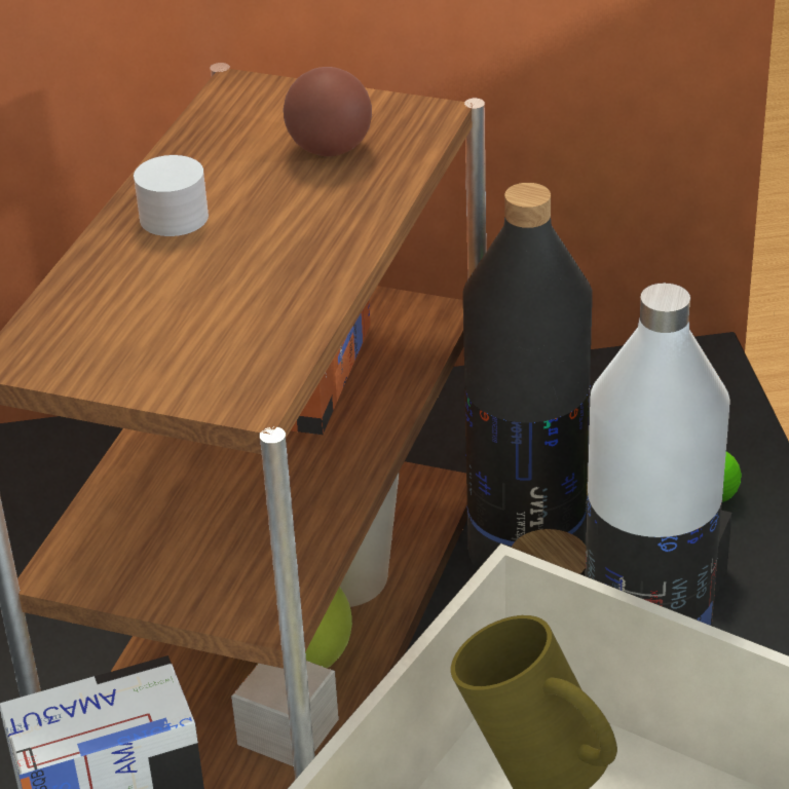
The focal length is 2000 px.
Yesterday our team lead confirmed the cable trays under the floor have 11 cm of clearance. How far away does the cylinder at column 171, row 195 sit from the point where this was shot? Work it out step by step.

Physical size ≈ 4.1 cm
Edges: (136, 200), (204, 191)
Size in the image = √((204 - 136)² + (200 - 191)²) = 69 px
Distance from the camera = focal length · physical size / size in the image = 2000 · 4.1 / 69 = 118.8 cm
